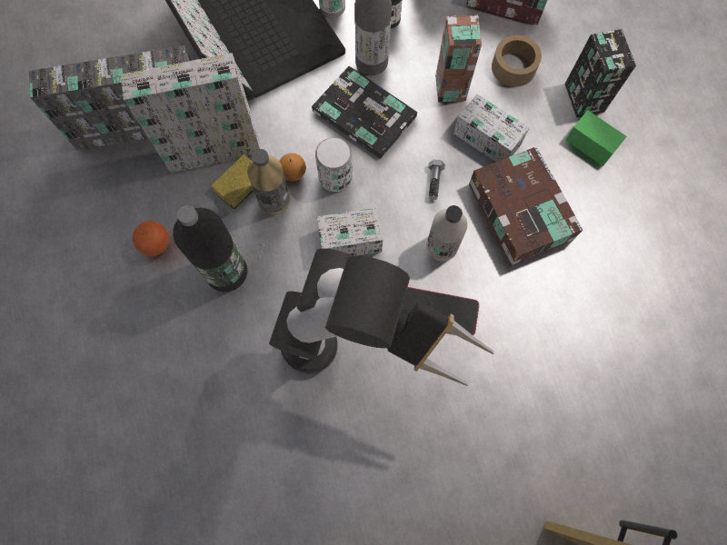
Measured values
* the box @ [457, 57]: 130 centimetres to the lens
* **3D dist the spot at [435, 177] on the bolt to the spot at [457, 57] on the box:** 25 centimetres
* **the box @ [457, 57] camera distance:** 130 centimetres
